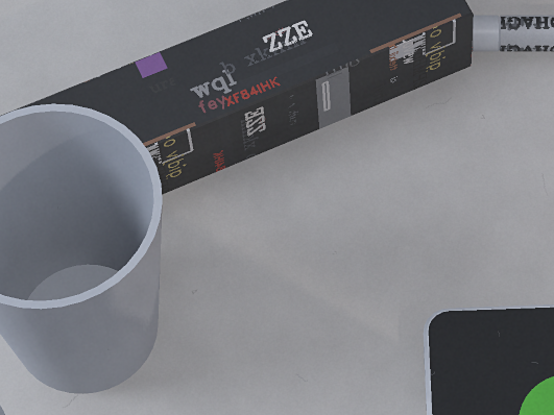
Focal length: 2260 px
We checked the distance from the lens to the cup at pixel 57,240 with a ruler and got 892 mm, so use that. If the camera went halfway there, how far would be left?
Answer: 446 mm.
